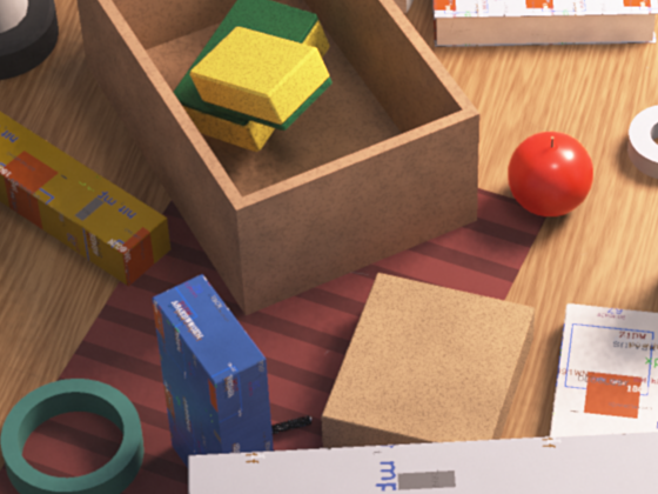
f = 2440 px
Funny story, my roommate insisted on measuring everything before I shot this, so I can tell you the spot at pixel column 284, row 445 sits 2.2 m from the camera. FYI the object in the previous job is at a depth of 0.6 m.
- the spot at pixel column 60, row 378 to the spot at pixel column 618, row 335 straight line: 0.5 m.
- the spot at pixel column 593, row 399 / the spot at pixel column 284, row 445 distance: 0.3 m.
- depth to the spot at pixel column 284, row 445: 2.2 m.
